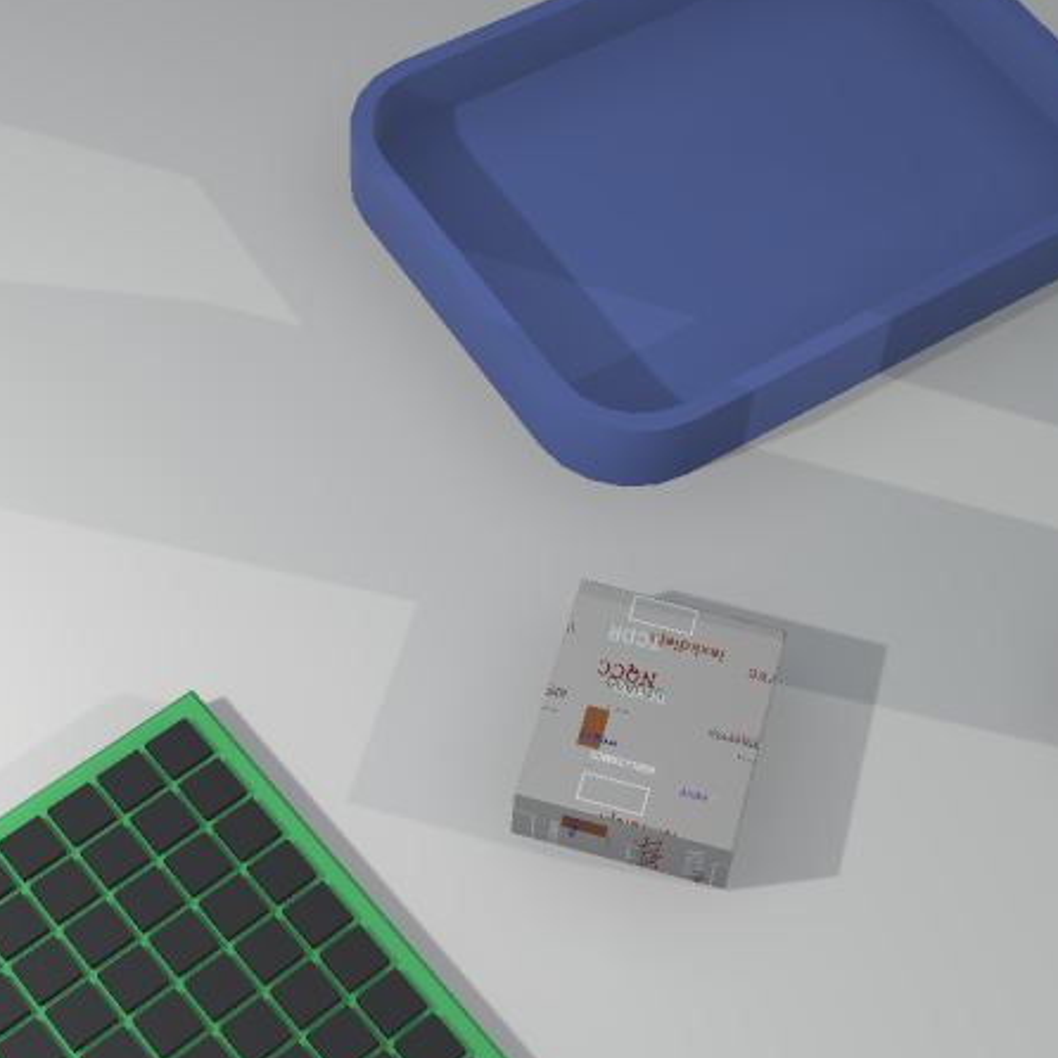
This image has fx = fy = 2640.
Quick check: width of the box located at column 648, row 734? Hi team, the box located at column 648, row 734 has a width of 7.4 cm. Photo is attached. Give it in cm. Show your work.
Actual size ≈ 7.4 cm, as given
Answer: 7.4 cm
